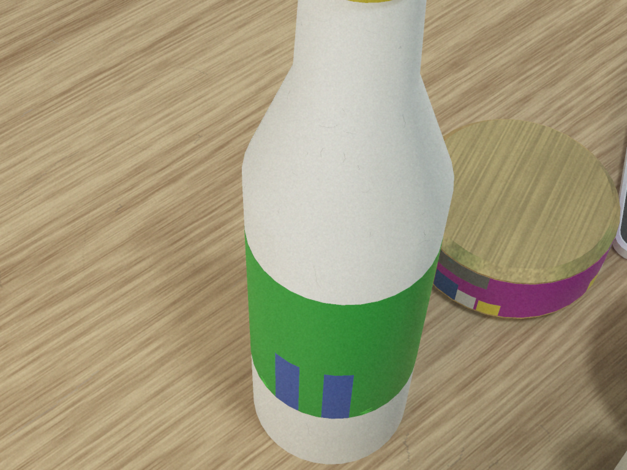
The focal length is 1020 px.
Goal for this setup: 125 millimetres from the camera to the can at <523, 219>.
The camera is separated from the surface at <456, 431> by 393 millimetres.
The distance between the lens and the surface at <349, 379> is 327 millimetres.
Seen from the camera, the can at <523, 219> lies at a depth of 408 millimetres.
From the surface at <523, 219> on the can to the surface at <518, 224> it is 4 millimetres.
